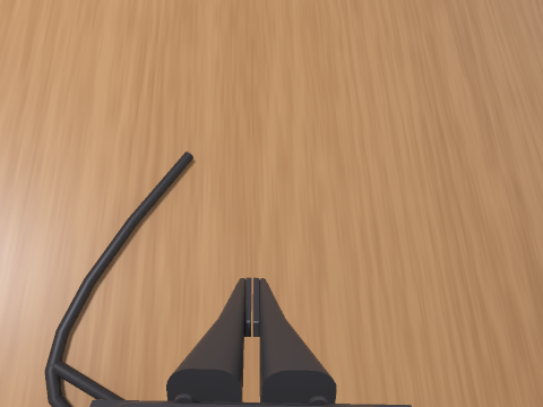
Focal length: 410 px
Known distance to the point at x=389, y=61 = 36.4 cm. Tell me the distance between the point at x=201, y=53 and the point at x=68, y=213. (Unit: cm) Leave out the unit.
15.1
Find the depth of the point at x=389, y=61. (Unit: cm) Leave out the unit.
36.4
